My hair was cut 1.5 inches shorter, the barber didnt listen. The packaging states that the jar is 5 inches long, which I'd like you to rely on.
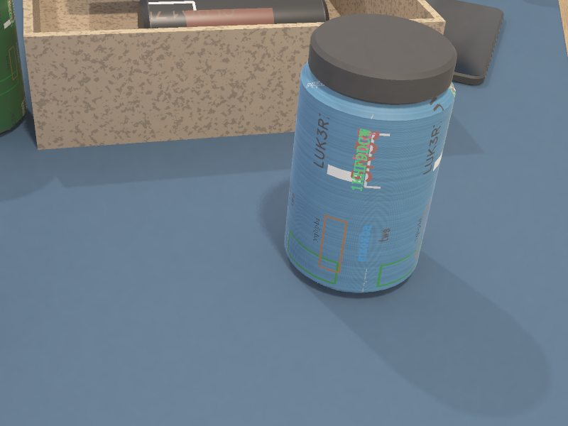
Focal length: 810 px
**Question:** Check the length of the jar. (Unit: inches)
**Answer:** 5

